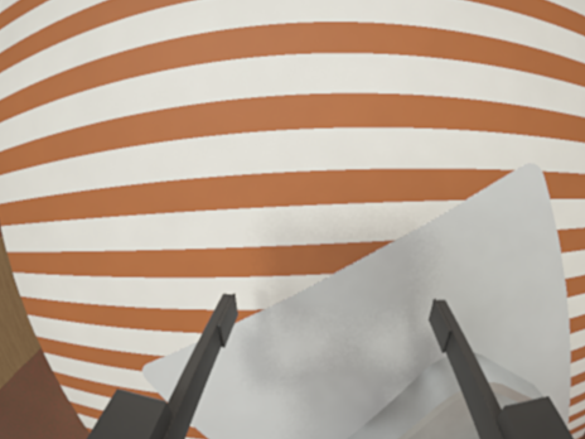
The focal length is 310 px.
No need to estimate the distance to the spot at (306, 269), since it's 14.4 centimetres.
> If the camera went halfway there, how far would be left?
That would be 7.2 centimetres.
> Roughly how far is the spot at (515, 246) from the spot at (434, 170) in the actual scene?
6.4 centimetres
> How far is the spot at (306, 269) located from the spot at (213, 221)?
I get 4.8 centimetres.
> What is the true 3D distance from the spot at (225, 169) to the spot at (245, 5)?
I get 7.5 centimetres.
